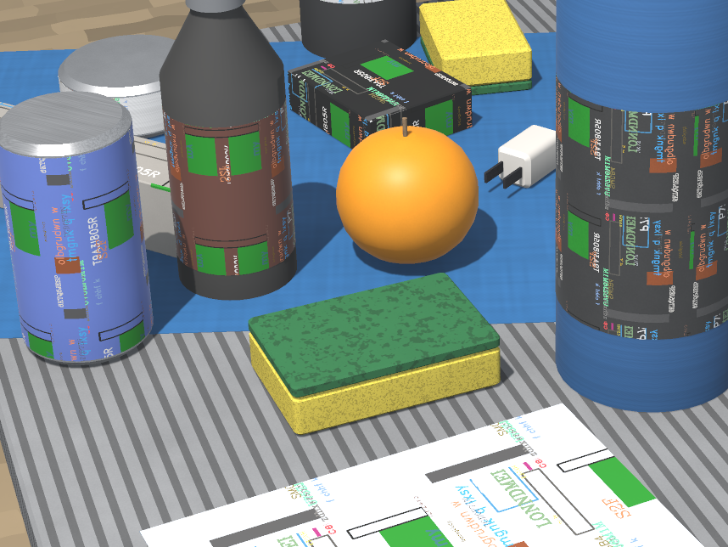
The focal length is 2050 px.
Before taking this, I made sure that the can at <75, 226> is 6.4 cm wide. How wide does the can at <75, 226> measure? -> 6.4 cm
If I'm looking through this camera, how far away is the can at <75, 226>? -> around 97 cm
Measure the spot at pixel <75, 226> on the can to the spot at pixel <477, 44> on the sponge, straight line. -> around 37 cm
